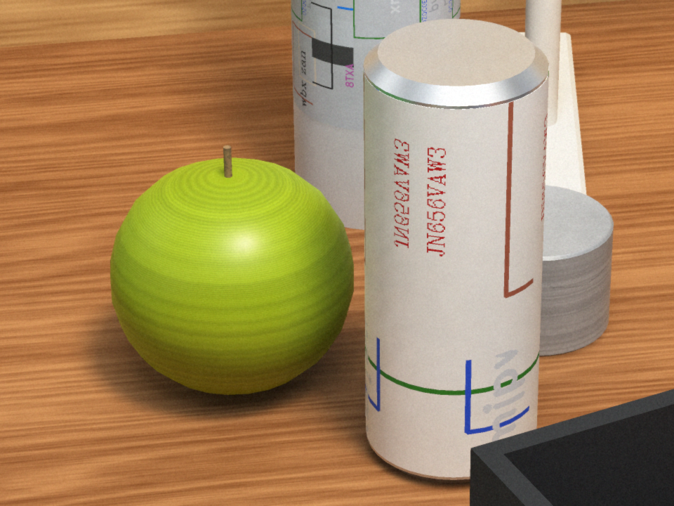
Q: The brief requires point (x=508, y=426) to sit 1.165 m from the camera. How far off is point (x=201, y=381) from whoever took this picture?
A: 0.772 m
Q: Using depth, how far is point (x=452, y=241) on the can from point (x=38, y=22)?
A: 0.366 m
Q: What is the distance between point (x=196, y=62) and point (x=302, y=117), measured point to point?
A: 0.138 m
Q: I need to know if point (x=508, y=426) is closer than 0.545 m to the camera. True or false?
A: false
